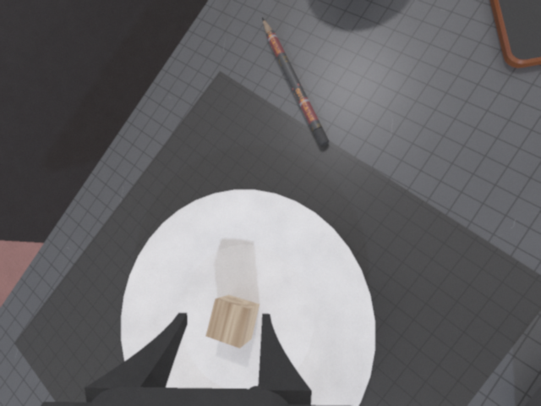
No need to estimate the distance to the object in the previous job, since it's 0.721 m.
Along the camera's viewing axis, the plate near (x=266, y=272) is 0.238 m out.
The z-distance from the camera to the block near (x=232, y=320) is 0.212 m.
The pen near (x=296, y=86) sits 0.255 m from the camera.
